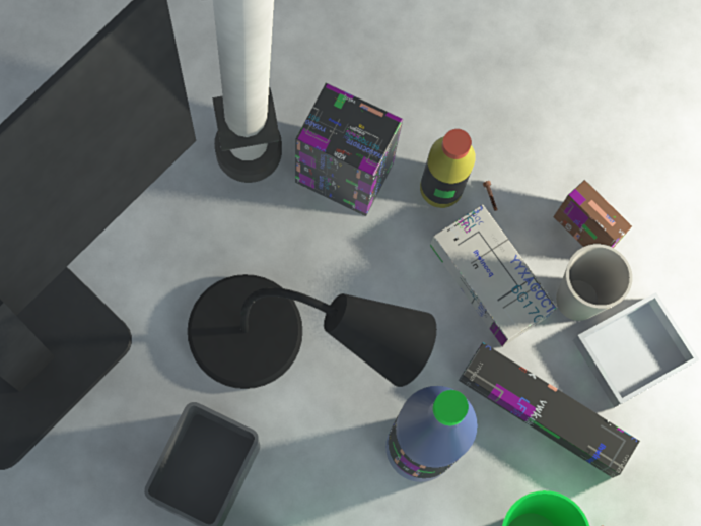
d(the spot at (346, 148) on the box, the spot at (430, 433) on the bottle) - 1.1 ft.
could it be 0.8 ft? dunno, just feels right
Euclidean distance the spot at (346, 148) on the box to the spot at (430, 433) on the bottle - 1.1 ft.
